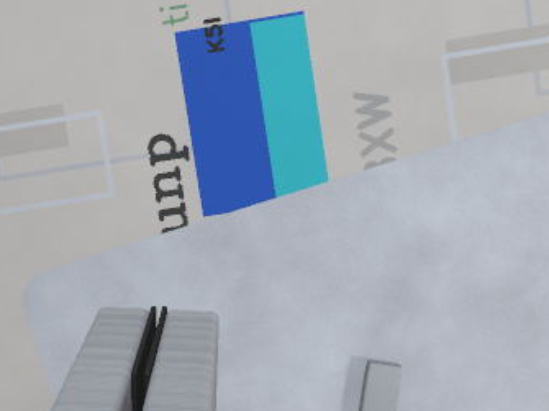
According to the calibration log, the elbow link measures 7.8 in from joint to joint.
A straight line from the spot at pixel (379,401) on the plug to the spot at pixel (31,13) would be 8.5 in long.
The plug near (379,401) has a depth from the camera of 9.7 in.
